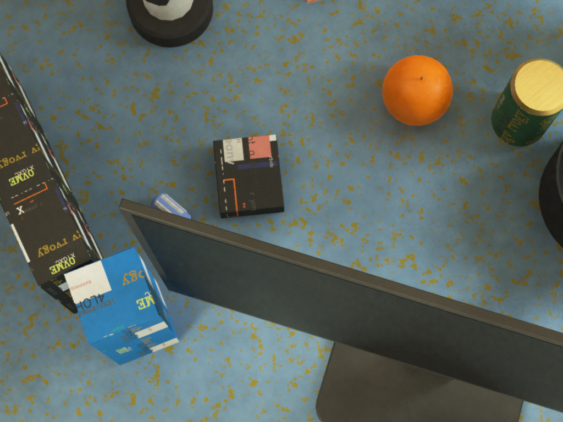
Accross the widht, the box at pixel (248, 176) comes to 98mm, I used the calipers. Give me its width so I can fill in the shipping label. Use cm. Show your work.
Real span = 9.8 cm (given)
There's nothing to calculate: the width is 9.8 cm.
